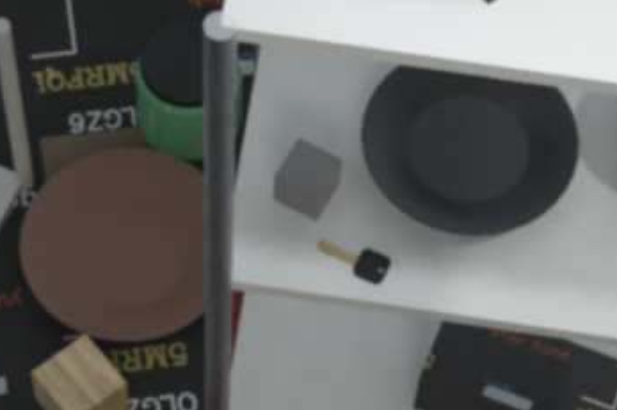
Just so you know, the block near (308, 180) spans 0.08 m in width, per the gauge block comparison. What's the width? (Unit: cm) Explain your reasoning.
Physical span ≈ 8.0 cm (as stated)
There's nothing to calculate: the width is 8.0 cm.
